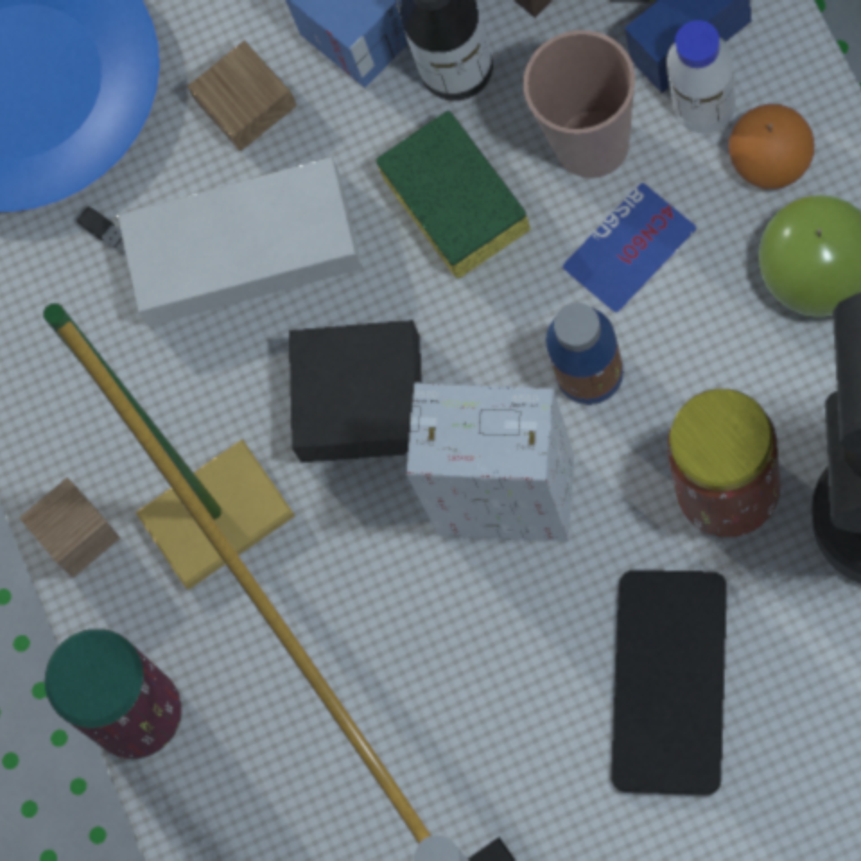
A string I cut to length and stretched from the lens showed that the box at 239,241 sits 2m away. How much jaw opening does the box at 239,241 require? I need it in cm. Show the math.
Distance = 200.0 cm, as given
Edge pixels: (224, 187), (253, 296)
Size in the image = √((253 - 224)² + (296 - 187)²) = 113 px
Focal length ≈ 2810 px
Real size = distance · size in the image / focal length = 200.0 · 113 / 2810 = 8.0 cm
